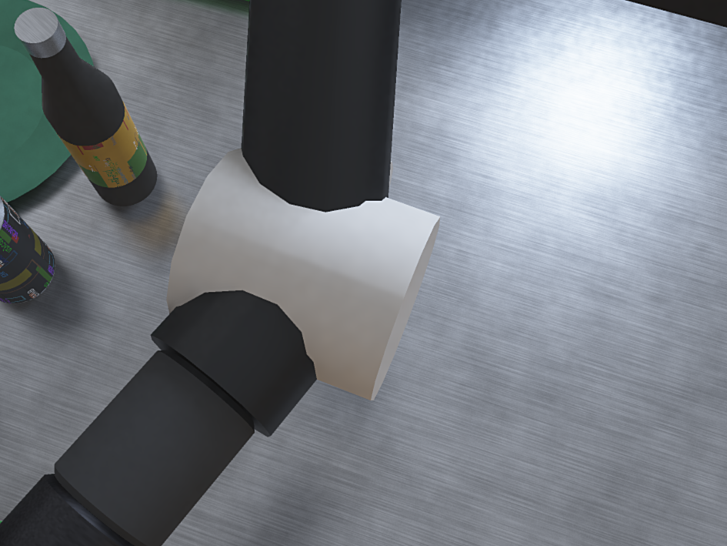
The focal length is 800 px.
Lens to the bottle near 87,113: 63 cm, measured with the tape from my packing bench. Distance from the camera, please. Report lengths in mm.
630

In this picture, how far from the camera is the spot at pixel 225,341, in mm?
334

